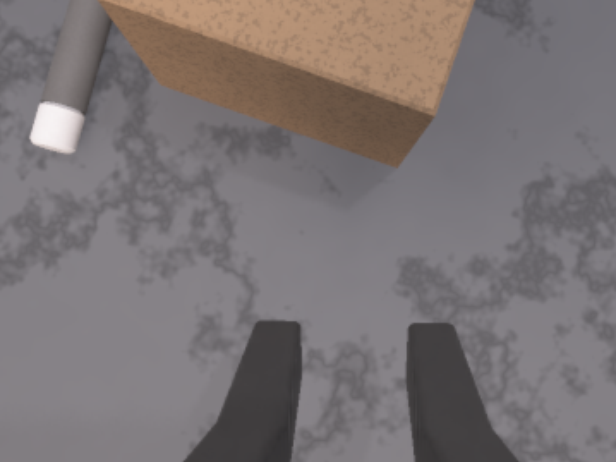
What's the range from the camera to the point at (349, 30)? 12.5 cm
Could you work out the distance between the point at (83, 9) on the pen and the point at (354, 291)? 9.6 cm
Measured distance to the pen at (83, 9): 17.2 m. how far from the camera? I think there's been a mix-up: it looks like 17.2 cm, not 17.2 m.
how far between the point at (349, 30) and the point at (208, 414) 10 cm
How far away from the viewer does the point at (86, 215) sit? 17.9 cm
